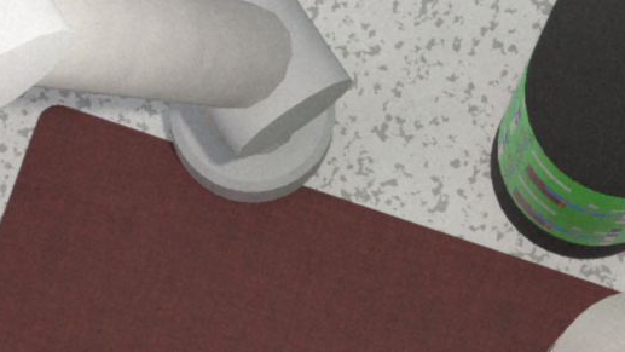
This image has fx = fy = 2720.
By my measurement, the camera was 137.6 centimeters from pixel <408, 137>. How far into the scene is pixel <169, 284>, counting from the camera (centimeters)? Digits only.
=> 135.7
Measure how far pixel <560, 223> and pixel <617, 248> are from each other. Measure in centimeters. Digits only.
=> 6.1
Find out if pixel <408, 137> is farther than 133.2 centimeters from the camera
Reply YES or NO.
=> YES
